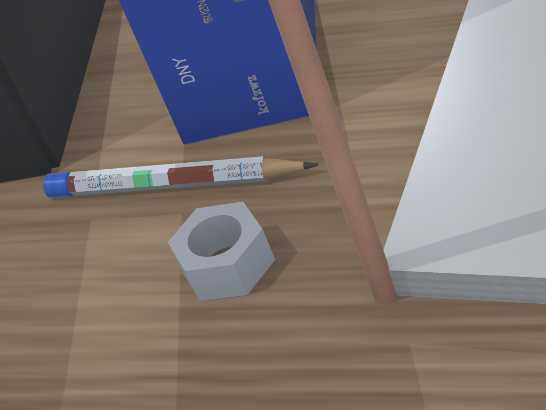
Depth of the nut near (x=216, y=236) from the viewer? 49.5 centimeters
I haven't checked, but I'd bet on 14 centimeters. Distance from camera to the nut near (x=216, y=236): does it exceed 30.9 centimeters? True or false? true
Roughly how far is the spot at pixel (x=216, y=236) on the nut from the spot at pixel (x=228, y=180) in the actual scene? 3.3 centimeters
